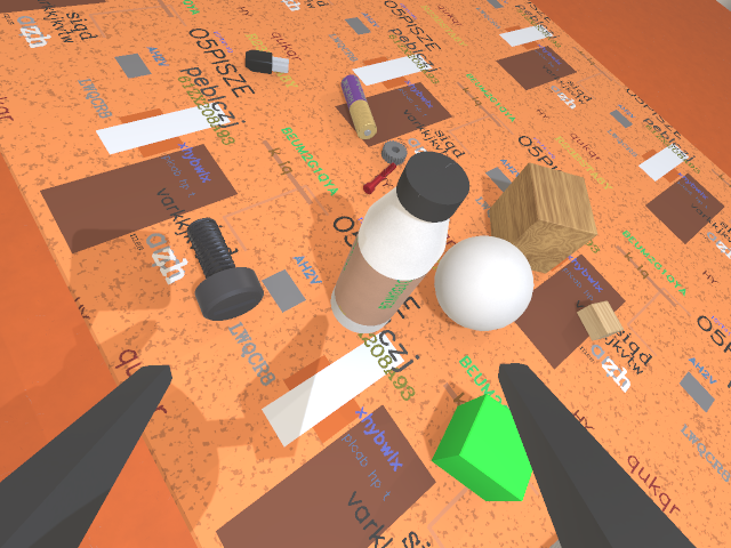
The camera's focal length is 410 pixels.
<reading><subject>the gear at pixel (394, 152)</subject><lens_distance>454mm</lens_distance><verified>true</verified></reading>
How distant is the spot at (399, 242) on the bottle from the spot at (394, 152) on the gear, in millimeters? Straight line: 243mm.
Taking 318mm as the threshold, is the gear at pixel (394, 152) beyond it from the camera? yes
